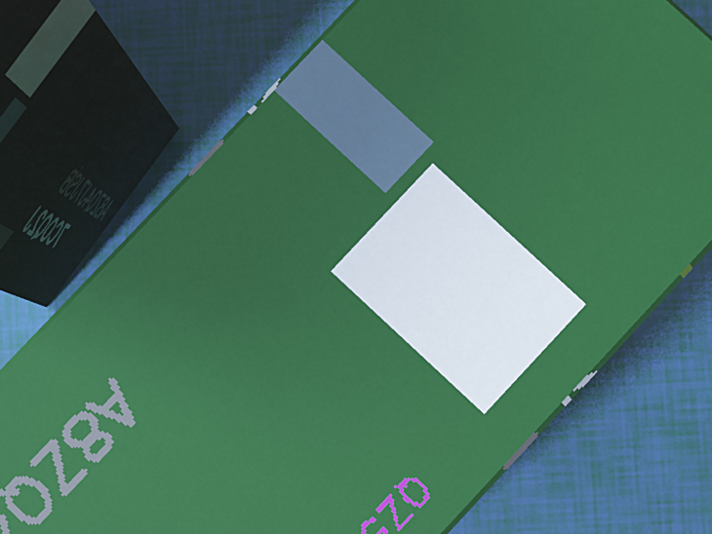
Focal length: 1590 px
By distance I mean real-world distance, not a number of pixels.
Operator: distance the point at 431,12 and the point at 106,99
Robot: 15.6 centimetres.
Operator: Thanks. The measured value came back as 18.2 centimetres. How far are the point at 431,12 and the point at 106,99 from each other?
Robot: 18.2 centimetres.
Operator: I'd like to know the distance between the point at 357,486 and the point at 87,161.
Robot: 21.7 centimetres.
